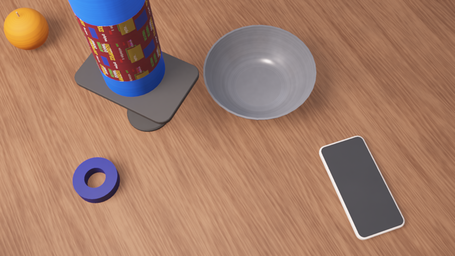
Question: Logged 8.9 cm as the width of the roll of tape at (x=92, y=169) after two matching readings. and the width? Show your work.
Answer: Physical size = 8.9 cm (your figure)
There's nothing to calculate: the width is 8.9 cm.
